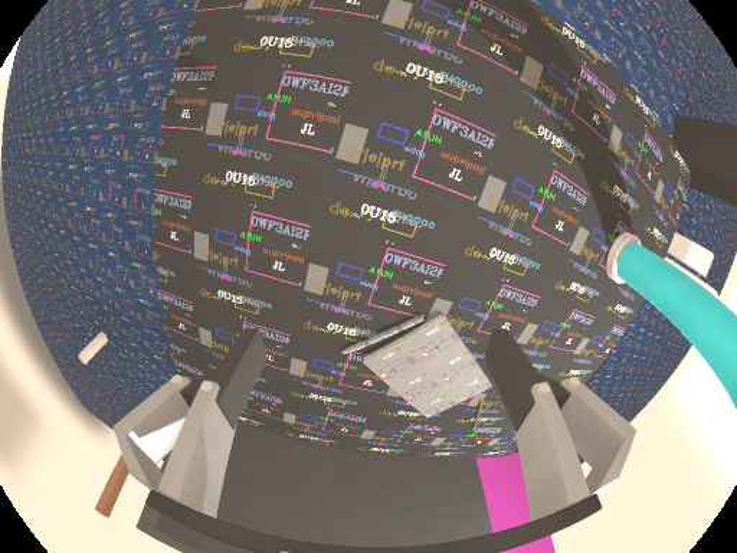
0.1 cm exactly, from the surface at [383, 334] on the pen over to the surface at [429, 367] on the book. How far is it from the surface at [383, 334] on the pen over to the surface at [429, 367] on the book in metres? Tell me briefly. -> Roughly 0.1 m. The 0.1 cm figure must have the wrong number or unit.
